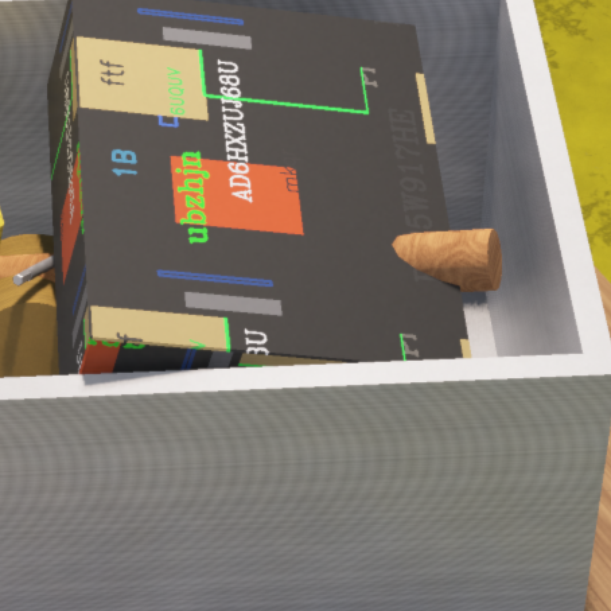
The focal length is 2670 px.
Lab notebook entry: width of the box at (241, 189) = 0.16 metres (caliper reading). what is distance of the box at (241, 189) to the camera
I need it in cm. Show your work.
Real size = 16.0 cm (given)
Endpoints: (52, 181), (438, 165)
Size in pixels = sqrt((438 - 52)**2 + (181 - 165)**2) = 386 px
Distance from the camera = focal length * real size / size in pixels = 2670 * 16.0 / 386 = 110.7 cm
